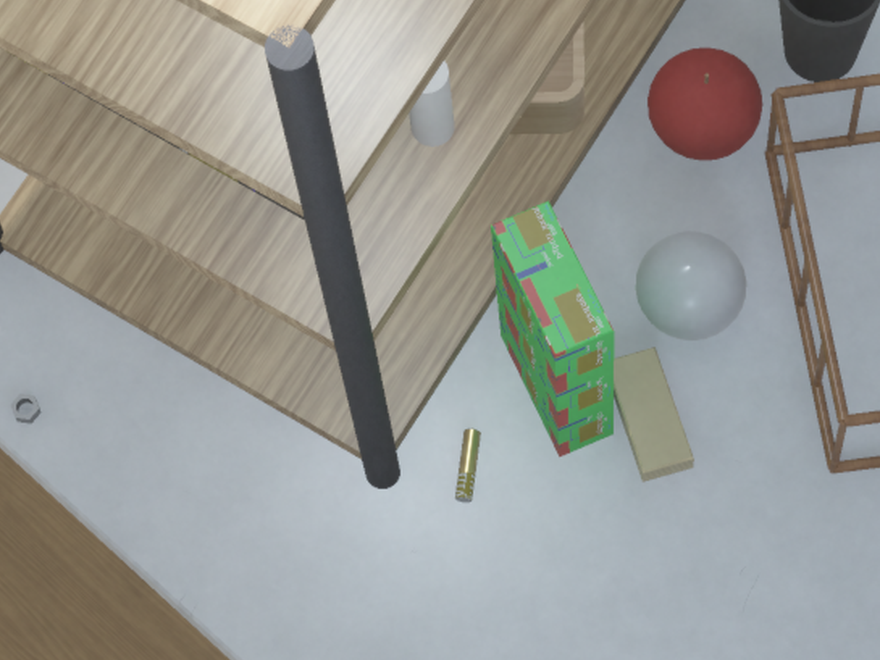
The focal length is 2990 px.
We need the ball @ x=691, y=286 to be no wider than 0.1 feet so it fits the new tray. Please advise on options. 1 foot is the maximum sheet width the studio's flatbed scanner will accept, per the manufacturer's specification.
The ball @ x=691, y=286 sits 5.9 feet from the camera.
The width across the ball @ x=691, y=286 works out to 0.2 feet.
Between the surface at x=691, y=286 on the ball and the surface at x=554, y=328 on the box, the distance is 0.5 feet.
